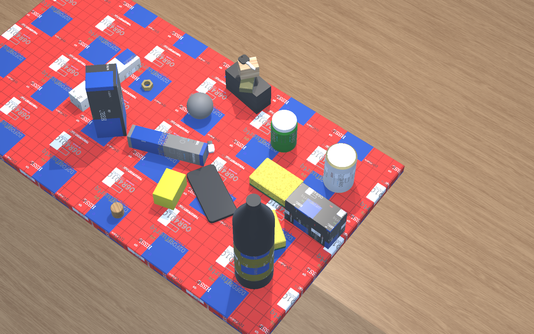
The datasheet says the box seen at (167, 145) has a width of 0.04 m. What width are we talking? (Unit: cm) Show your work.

Actual size = 4.0 cm (your figure)
Answer: 4.0 cm
